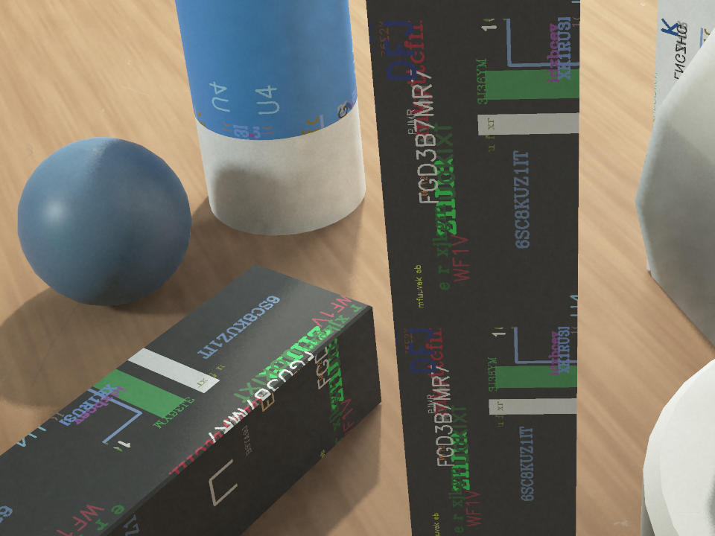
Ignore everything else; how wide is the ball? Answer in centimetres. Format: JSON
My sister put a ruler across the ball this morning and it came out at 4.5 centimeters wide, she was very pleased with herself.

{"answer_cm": 4.5}

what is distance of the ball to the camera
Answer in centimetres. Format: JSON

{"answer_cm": 35.5}

